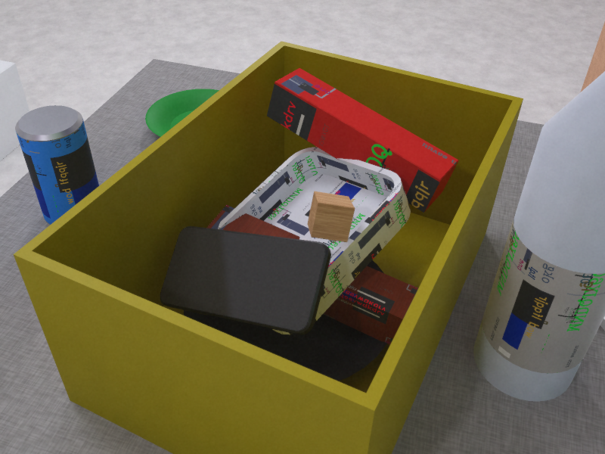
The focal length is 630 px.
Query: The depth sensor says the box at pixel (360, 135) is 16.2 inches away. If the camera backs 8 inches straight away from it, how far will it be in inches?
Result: 24.2 inches
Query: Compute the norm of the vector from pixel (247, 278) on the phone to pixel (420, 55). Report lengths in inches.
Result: About 73.8 inches
